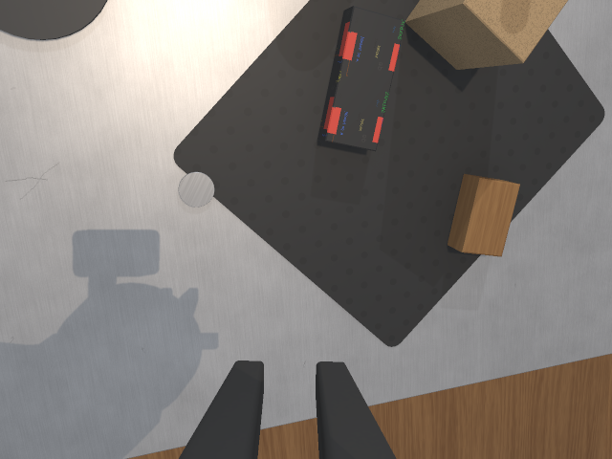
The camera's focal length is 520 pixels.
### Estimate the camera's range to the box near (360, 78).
approx. 373mm

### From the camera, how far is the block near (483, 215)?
approx. 421mm

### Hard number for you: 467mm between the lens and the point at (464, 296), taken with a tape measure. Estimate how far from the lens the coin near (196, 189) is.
approx. 383mm

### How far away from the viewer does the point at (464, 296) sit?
467mm

